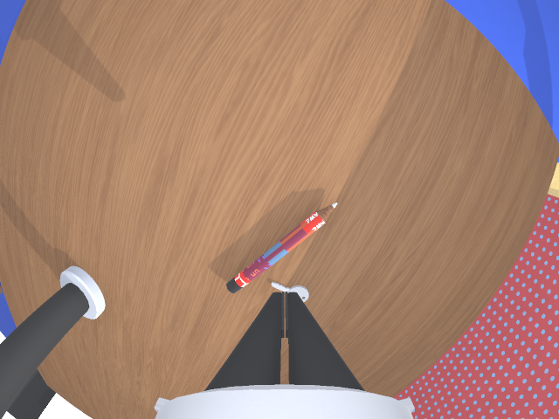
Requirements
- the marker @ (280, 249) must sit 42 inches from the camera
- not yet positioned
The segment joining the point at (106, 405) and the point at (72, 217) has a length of 28.3 inches.
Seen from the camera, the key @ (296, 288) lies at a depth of 9.7 inches.
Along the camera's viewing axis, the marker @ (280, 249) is 8.7 inches out.
